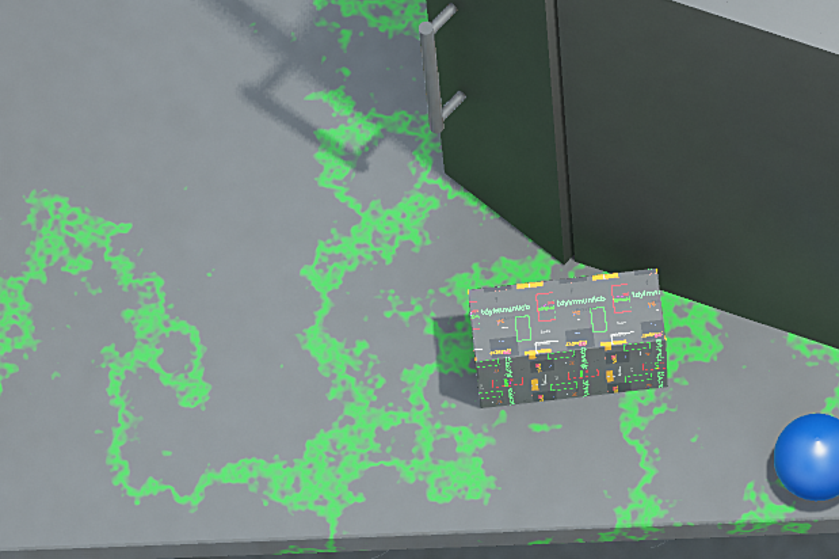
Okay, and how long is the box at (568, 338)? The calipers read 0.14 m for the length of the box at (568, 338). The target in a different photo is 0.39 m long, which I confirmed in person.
0.14 m.
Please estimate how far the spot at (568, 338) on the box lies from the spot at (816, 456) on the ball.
0.2 m
